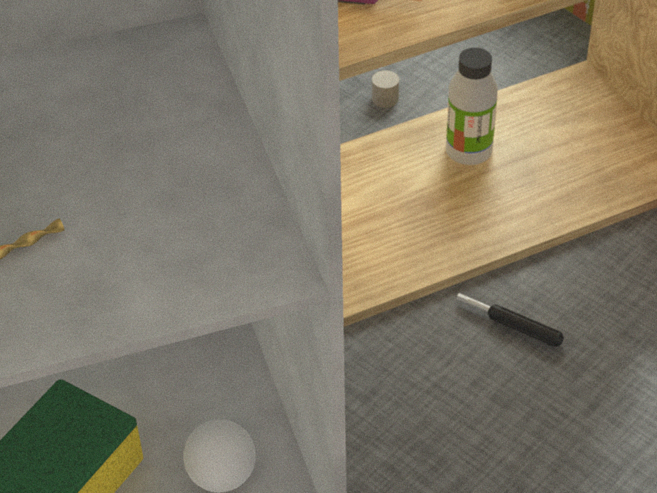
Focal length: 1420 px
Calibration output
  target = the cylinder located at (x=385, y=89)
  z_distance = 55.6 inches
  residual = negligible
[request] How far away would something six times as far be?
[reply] 333.6 inches
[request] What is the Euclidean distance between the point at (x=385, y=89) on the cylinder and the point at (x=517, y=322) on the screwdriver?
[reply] approximately 12.4 inches
